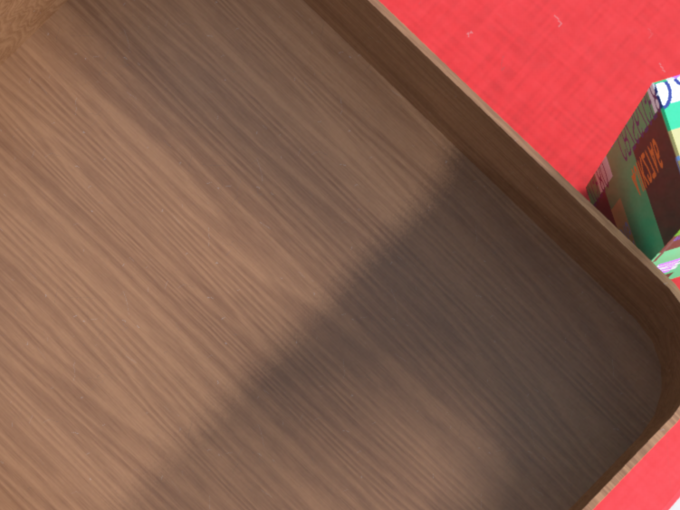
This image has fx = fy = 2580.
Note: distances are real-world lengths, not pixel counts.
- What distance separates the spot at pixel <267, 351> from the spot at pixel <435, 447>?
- 6.7 centimeters.
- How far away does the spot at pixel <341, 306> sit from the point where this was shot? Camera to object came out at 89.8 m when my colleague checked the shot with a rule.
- It looks closer to 89.8 centimeters, so I'd double-check that 89.8 m.
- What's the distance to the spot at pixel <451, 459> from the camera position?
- 89.1 centimeters.
